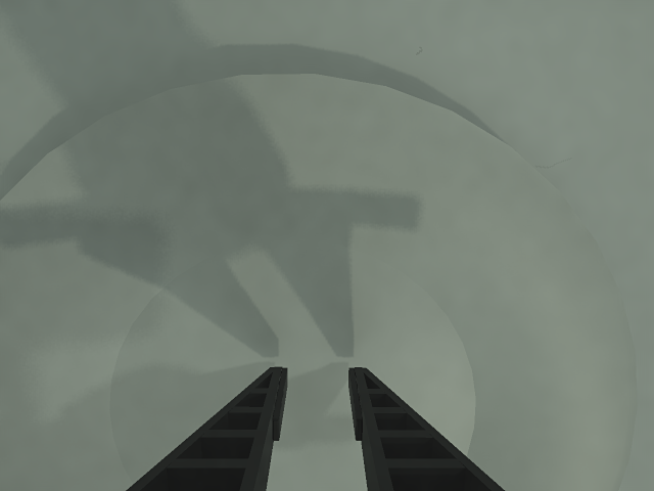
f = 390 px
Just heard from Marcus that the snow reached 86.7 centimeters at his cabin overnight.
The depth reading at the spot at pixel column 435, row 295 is 14.3 centimeters.
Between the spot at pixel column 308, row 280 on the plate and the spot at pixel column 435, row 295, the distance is 4.7 centimeters.
